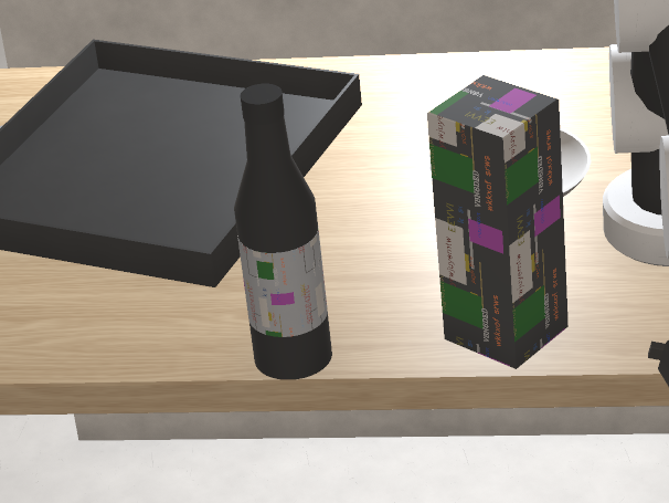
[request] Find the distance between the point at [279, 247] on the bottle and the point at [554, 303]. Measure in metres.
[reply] About 0.2 m.
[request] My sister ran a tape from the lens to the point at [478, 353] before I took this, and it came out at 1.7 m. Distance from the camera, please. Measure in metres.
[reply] The depth is 1.7 m.
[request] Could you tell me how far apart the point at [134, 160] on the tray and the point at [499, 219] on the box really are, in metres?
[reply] Straight line: 0.5 m.
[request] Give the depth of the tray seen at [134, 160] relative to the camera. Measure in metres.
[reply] It's 2 m away.
